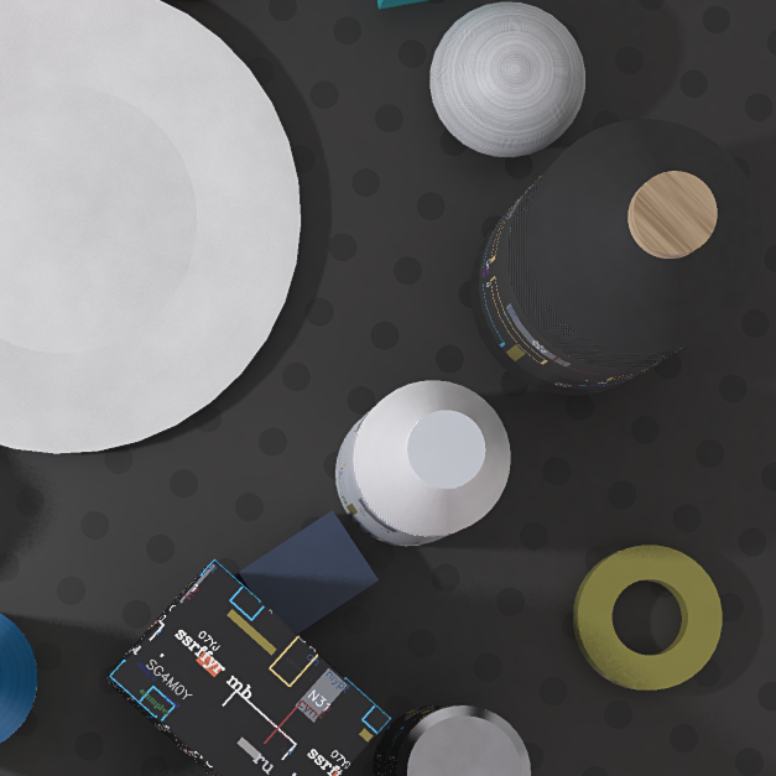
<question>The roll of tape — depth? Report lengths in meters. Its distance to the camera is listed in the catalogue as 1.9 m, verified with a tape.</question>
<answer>1.9</answer>
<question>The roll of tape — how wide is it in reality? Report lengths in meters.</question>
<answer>0.06</answer>
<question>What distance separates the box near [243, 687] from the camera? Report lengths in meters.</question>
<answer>1.74</answer>
